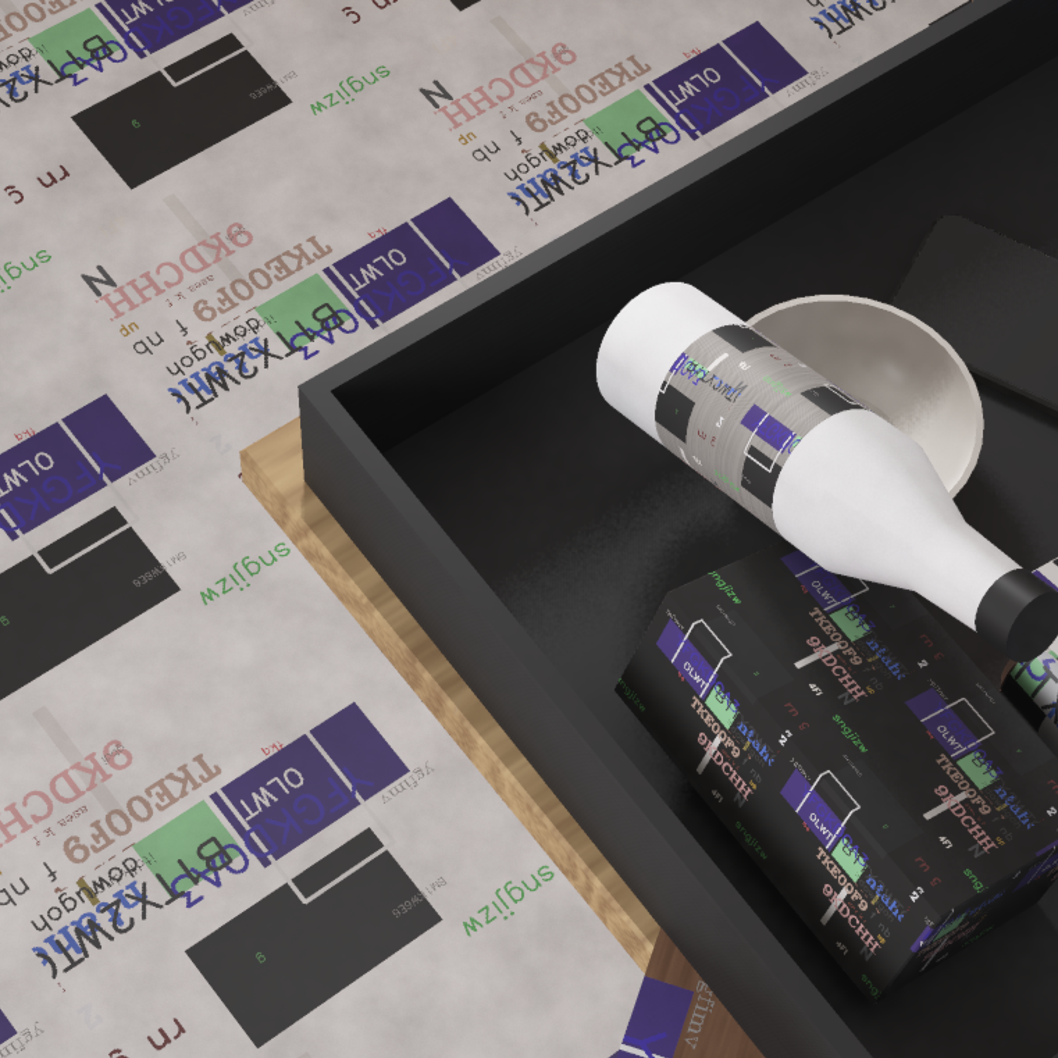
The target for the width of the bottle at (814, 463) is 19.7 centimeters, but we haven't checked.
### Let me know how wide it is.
approximately 5.9 centimeters

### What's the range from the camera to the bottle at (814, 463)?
approximately 103.4 centimeters

